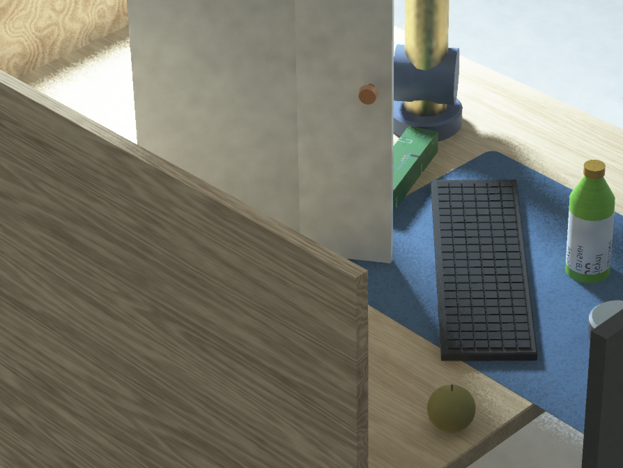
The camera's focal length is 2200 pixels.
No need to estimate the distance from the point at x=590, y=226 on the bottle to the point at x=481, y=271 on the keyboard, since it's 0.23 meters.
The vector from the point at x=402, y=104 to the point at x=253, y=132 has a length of 0.61 meters.
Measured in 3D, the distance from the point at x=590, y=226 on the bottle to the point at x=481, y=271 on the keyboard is 0.23 meters.
